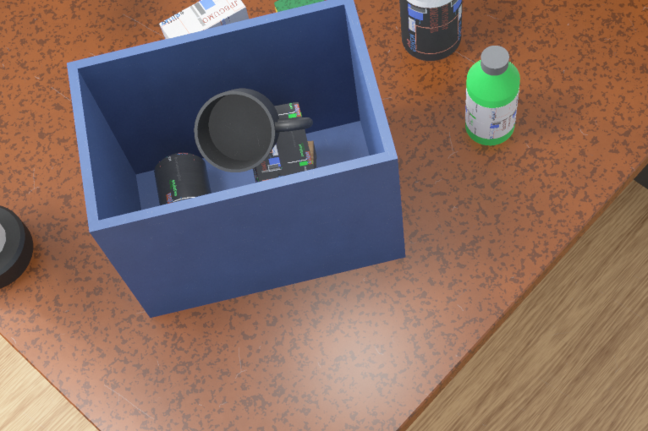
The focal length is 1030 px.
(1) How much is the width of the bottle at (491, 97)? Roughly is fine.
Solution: 6cm
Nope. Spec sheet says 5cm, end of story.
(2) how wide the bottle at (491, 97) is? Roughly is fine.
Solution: 5cm
